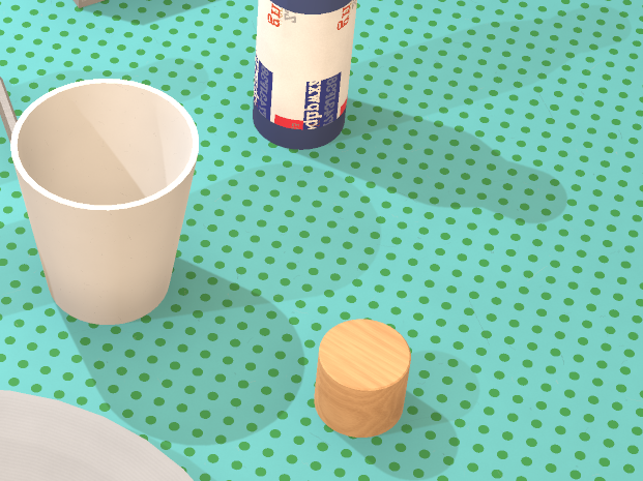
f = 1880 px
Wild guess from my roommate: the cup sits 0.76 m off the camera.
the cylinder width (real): 0.04 m
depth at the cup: 0.92 m
